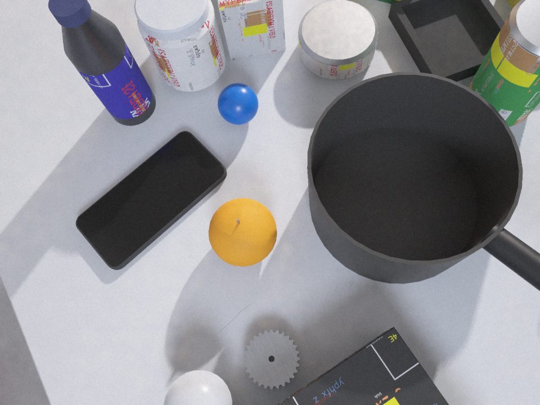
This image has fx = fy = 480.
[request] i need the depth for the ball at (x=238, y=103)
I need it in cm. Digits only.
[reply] 48
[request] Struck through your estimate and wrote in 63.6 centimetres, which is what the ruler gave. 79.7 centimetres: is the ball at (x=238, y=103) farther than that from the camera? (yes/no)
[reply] No.
